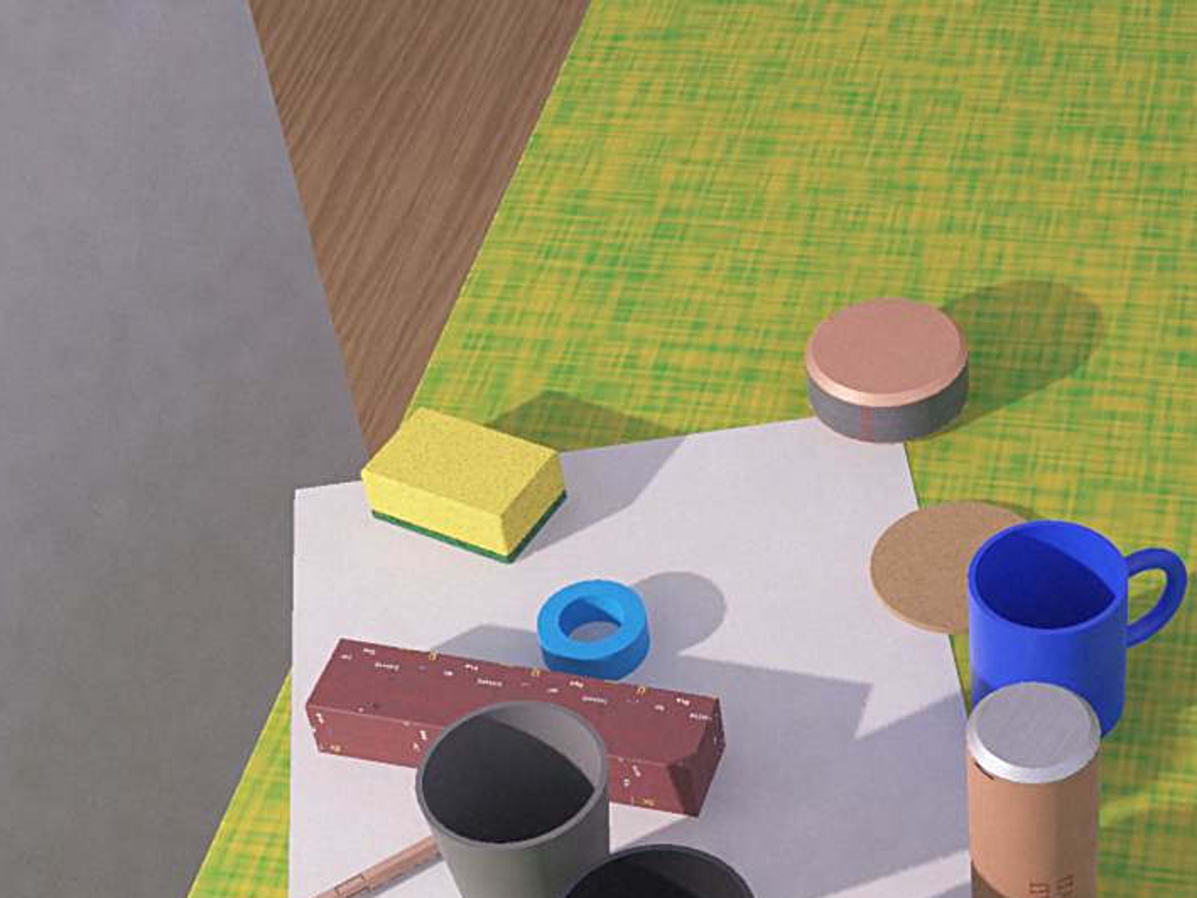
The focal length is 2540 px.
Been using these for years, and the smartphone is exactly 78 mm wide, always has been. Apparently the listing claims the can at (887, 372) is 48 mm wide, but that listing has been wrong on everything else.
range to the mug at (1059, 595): 1189 mm
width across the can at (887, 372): 83 mm
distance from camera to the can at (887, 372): 1308 mm
